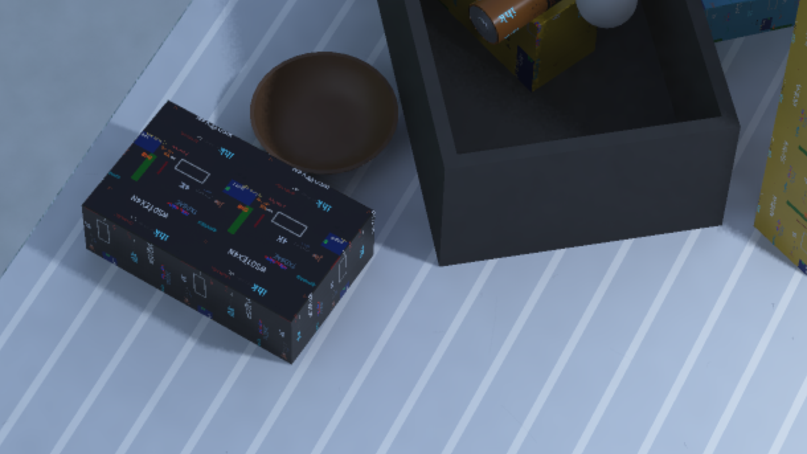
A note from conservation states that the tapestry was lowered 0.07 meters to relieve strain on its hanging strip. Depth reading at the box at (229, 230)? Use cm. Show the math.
Actual span ≈ 11.6 cm
Edges: (186, 303), (270, 154)
Apparent span = √((270 − 186)² + (303 − 154)²) = 171 px
Focal length ≈ 3080 px
Depth = focal length × actual span / apparent span = 3080 × 11.6 / 171 = 208.9 cm
